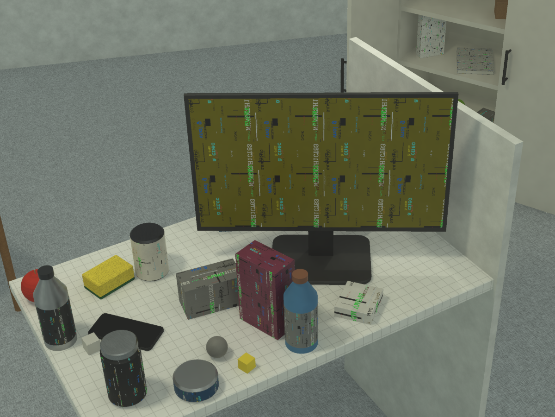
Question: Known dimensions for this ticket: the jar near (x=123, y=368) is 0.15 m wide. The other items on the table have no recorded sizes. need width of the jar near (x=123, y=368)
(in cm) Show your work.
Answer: Actual size = 15.0 cm (given)
No estimate is needed, so the answer is 15.0 cm.
